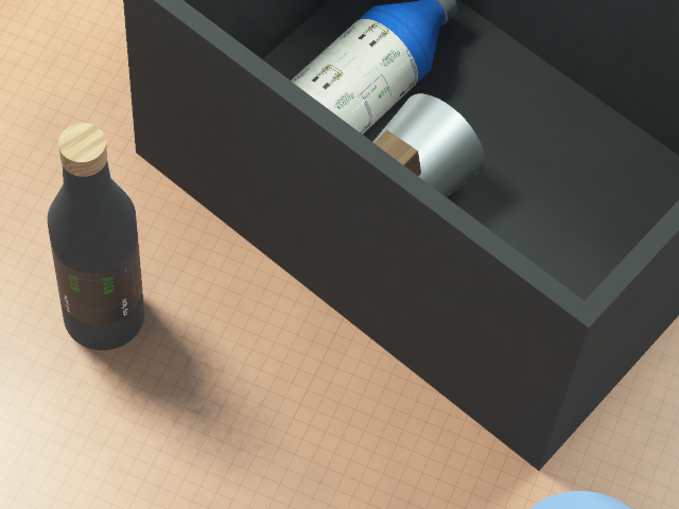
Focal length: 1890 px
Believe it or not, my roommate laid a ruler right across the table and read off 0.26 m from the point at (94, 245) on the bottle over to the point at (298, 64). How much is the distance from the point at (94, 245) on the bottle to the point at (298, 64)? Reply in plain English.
I'll go with the given 0.26 m.
